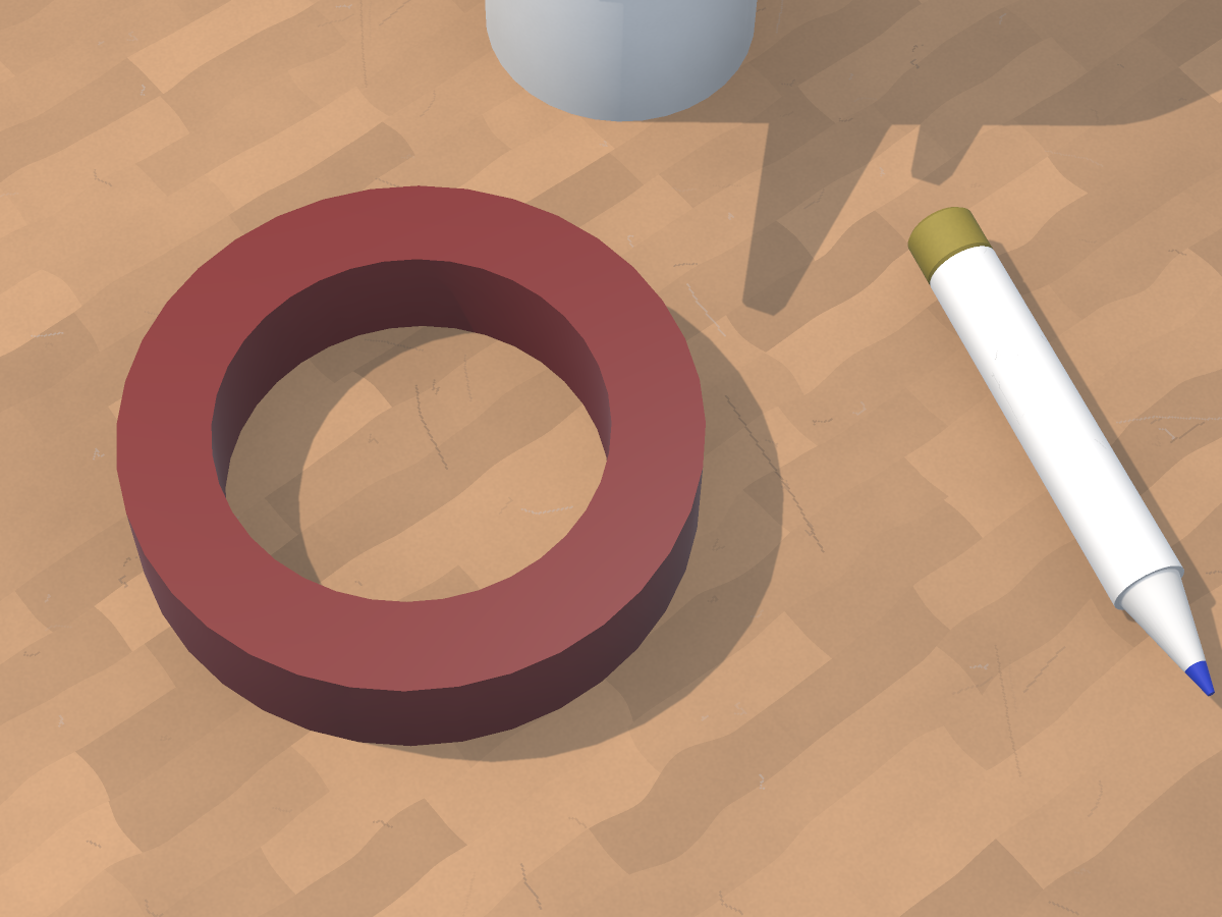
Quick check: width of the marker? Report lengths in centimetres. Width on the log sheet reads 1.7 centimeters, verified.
1.7 cm

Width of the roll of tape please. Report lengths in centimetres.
13.1 cm

